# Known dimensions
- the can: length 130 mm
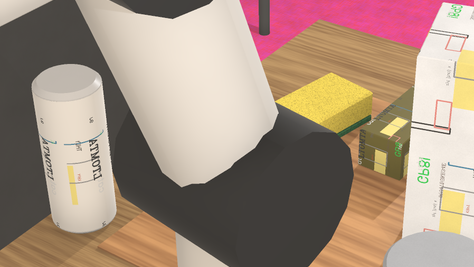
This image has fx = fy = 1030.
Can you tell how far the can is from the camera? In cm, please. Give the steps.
True size = 13.0 cm (given)
Edge pixels: (64, 64), (83, 233)
Size in pixels = √((83 − 64)² + (233 − 64)²) = 170 px
Depth = focal length × true size ÷ size in pixels = 1030 × 13.0 ÷ 170 = 78.8 cm
